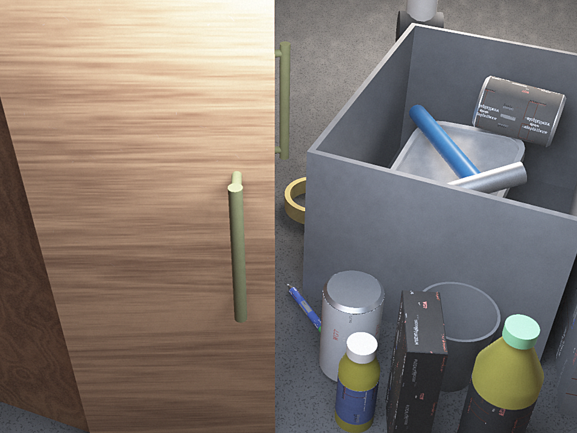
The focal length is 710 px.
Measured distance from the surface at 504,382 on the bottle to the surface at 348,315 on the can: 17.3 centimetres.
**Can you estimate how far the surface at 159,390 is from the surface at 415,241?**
32 centimetres

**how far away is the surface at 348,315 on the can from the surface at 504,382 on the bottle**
17.3 centimetres

